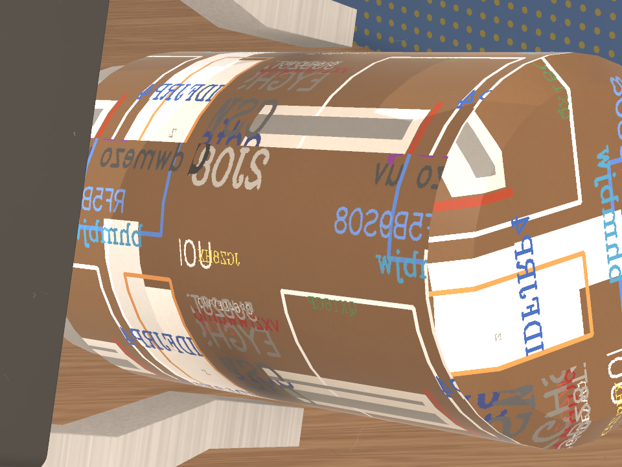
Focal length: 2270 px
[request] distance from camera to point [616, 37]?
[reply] 315.6 centimetres
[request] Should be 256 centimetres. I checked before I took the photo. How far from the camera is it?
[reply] 256 centimetres
